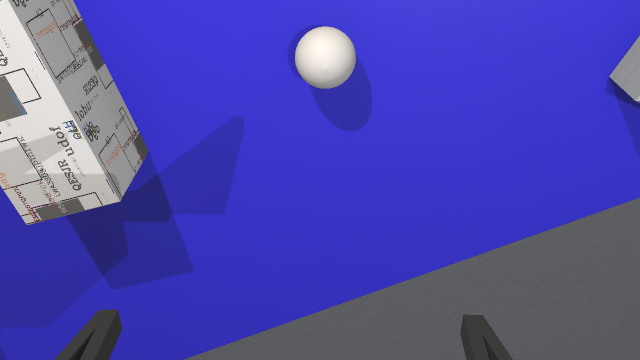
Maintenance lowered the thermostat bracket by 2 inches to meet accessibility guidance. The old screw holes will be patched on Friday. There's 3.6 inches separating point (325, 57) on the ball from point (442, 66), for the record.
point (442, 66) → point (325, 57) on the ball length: 3.6 inches
